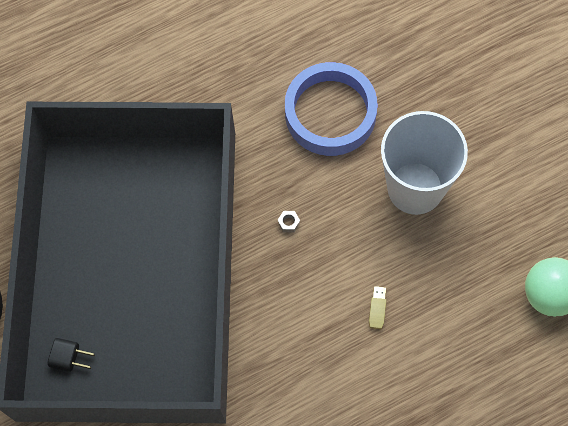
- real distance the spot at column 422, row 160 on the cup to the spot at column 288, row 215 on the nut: 147 mm.
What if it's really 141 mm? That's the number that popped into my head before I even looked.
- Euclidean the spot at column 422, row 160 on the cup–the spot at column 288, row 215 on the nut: 147 mm.
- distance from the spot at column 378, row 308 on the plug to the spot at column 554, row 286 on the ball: 171 mm.
